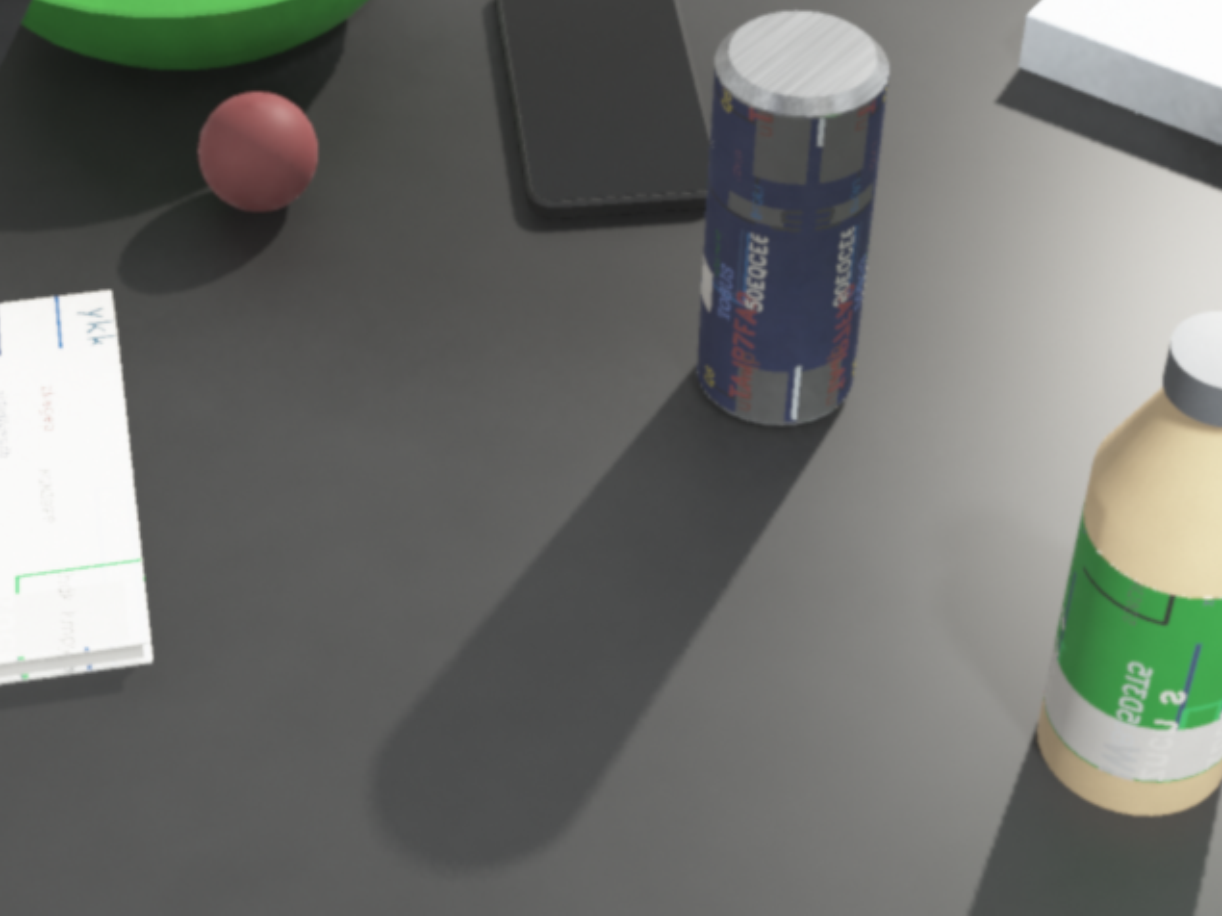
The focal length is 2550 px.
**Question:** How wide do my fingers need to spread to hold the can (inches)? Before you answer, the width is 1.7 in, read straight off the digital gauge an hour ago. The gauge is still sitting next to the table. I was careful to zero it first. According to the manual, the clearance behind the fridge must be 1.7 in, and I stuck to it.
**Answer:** 1.7 in

